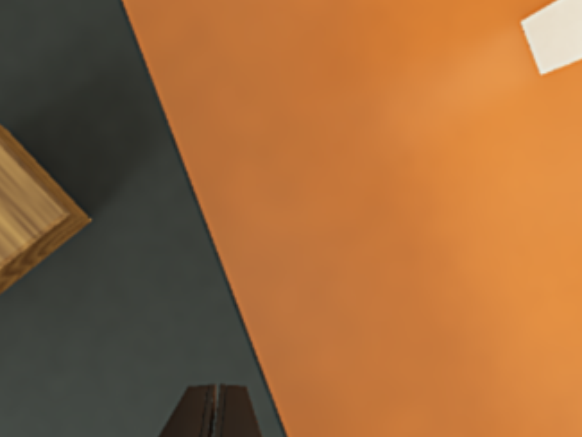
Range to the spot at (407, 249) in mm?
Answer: 1099 mm.
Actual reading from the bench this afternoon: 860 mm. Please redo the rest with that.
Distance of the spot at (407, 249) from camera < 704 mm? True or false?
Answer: False.
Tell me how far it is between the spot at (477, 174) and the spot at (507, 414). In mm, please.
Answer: 523 mm.
